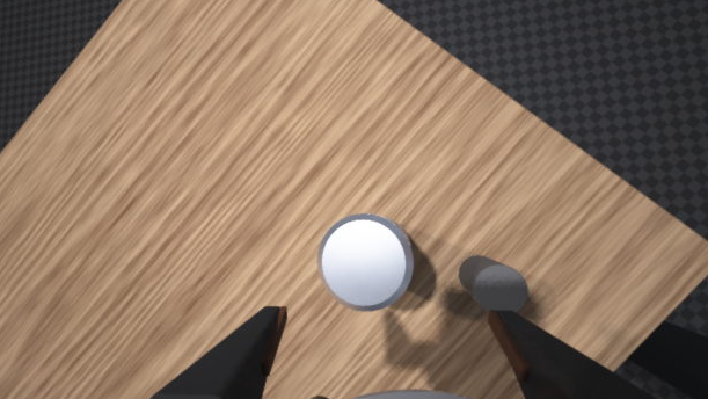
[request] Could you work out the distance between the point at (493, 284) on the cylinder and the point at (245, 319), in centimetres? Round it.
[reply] About 23 cm.
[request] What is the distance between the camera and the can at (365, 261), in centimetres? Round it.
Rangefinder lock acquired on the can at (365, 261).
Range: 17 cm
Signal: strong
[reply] 17 cm.
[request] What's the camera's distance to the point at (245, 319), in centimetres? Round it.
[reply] About 32 cm.
